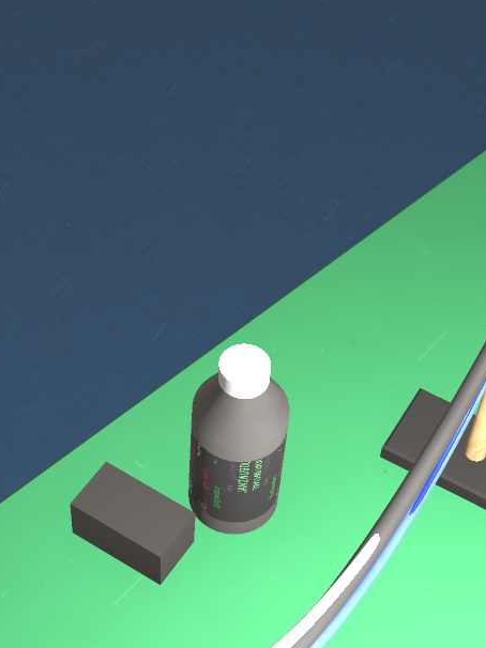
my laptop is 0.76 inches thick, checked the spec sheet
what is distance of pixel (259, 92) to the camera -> Around 82.3 inches.
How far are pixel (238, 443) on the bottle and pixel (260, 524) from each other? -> Around 4 inches.
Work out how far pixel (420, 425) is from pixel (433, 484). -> Around 6.4 inches.
